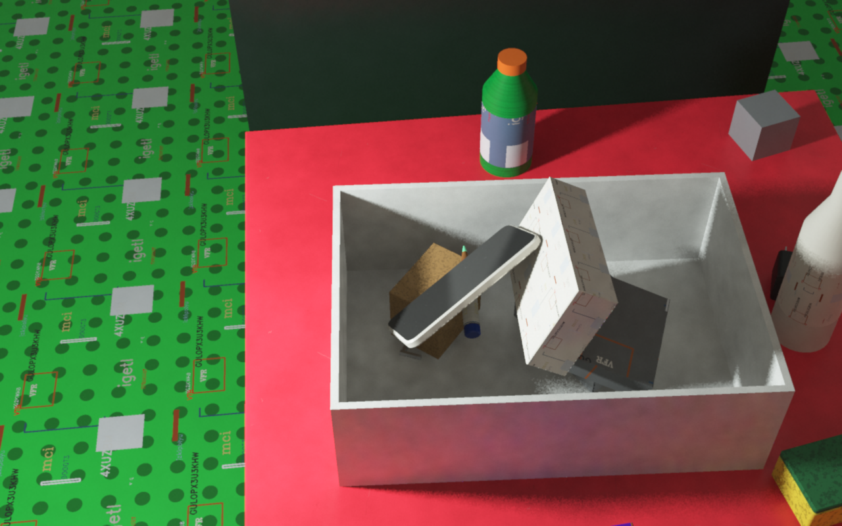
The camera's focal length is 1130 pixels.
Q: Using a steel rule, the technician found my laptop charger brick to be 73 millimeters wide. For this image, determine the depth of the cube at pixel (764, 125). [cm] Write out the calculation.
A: Real size: about 8.0 cm
Edge pixels: (729, 135), (798, 114)
Apparent size = sqrt((798 - 729)^2 + (135 - 114)^2) = 72 px
Distance from the camera = focal length * real size / apparent size = 1130 * 8.0 / 72 = 125.6 cm
